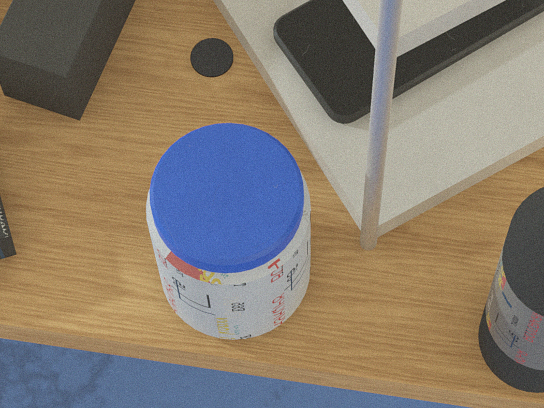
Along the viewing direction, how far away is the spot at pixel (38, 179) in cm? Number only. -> 89.9
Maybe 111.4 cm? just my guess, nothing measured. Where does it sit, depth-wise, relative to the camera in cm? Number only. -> 89.9
